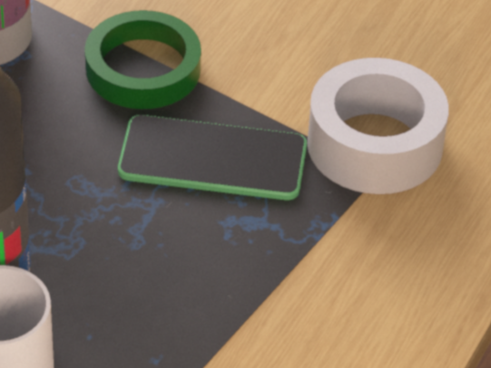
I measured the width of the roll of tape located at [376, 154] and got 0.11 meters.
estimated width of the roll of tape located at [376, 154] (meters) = 0.11
